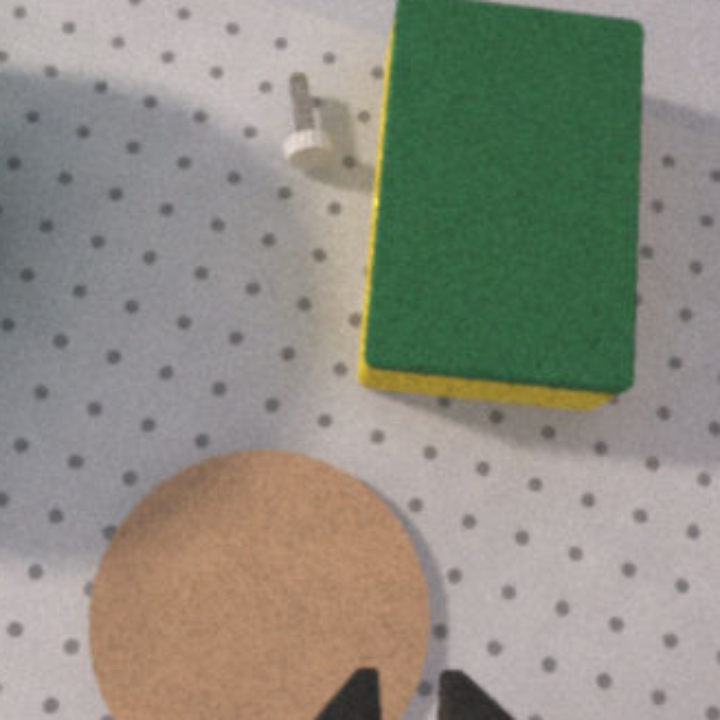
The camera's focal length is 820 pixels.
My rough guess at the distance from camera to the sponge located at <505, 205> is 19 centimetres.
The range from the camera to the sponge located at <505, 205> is 24 centimetres.
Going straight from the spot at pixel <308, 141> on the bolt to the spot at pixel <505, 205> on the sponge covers 6 centimetres.
